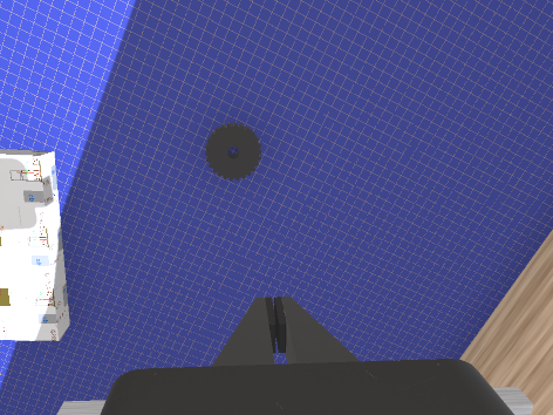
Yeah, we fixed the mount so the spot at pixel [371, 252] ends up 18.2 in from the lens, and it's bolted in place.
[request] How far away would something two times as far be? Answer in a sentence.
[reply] That comes to 36.4 in.
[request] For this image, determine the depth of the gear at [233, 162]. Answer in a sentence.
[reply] The depth is 14.9 in.
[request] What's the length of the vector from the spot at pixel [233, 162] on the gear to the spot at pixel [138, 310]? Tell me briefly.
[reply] Straight line: 8.7 in.
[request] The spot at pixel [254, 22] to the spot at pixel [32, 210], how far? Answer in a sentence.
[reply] It comes to 11.5 in.
